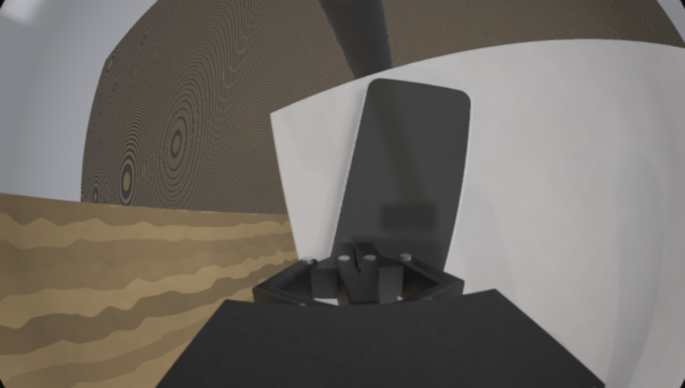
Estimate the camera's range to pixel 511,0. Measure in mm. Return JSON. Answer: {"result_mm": 931}
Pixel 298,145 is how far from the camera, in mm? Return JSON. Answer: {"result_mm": 170}
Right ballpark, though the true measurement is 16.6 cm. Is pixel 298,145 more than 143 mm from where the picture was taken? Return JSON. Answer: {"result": true}
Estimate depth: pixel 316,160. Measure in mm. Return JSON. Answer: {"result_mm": 161}
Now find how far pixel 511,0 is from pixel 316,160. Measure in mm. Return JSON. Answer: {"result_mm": 1785}
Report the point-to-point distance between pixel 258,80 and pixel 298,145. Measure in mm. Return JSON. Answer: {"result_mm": 1367}
